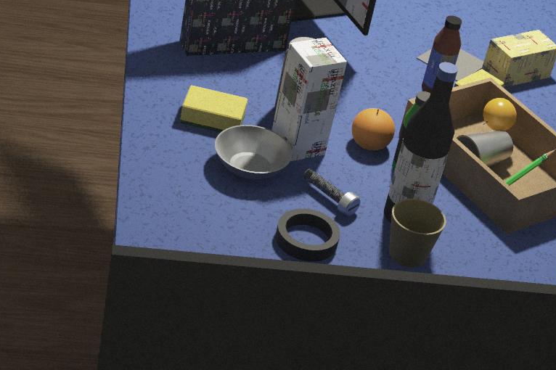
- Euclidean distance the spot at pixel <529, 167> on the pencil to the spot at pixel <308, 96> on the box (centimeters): 41
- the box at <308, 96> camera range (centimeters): 231
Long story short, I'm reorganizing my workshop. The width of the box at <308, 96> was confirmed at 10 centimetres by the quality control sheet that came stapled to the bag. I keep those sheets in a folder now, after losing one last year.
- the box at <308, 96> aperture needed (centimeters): 10
